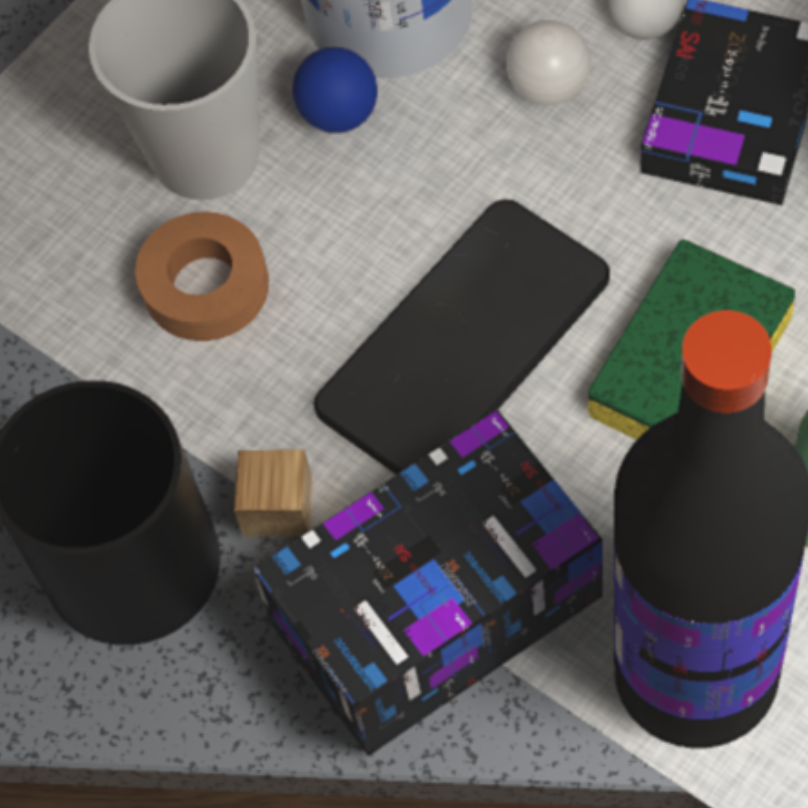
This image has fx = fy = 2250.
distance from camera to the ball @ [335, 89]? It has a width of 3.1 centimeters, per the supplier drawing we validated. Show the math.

Actual span: about 3.1 cm (from the question)
Endpoints: (293, 90), (376, 90)
Span in pixels = 376 - 293 = 83 px
Depth = focal length * actual span / span in pixels = 2250 * 3.1 / 83 = 84.0 cm
